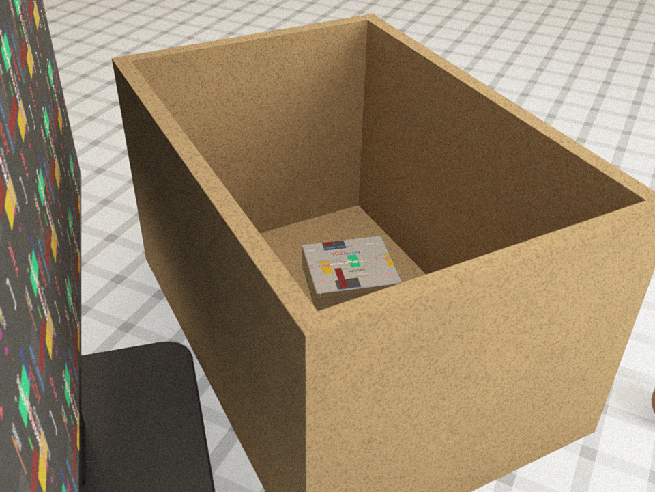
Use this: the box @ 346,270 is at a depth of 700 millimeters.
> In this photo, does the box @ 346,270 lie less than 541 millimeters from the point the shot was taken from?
No.
